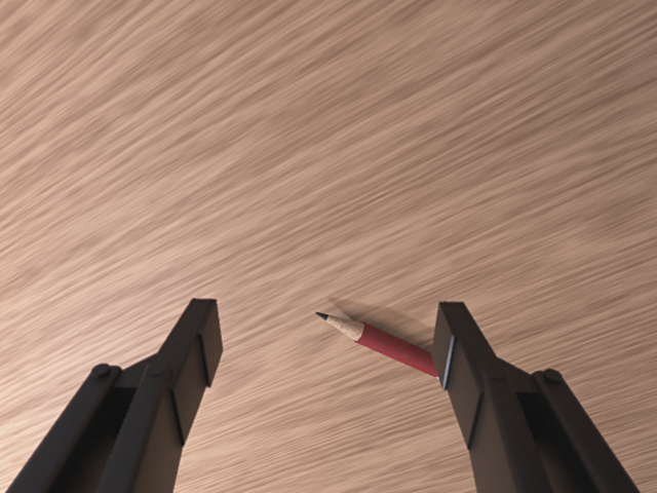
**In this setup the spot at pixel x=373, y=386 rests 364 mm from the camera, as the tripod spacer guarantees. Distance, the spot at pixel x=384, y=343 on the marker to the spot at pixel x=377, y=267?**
around 60 mm

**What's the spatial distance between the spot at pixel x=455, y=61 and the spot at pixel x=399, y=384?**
around 255 mm

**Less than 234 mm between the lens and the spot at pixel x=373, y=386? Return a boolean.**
false

